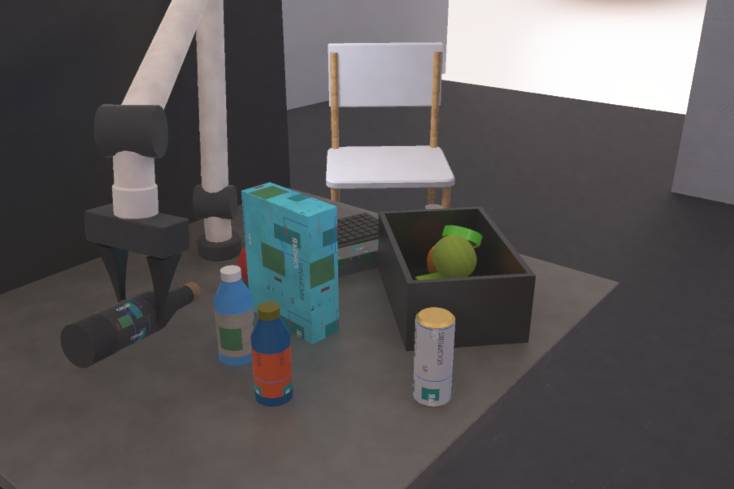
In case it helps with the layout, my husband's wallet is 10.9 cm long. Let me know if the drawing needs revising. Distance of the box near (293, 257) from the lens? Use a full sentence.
Measured from the camera, the box near (293, 257) is 110.9 cm away.
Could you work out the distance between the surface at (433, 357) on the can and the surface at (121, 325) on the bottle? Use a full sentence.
The distance from the surface at (433, 357) on the can to the surface at (121, 325) on the bottle is 41.6 cm.
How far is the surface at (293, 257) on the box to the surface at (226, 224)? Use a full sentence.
In the real scene, the surface at (293, 257) on the box and the surface at (226, 224) are separated by 36 cm, point to point.
